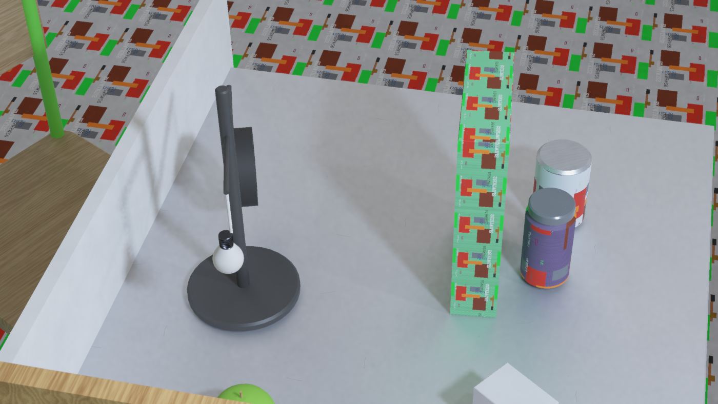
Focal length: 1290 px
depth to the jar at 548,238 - 5.4 feet
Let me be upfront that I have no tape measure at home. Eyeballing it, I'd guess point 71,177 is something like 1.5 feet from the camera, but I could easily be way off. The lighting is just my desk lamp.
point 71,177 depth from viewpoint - 8.5 feet
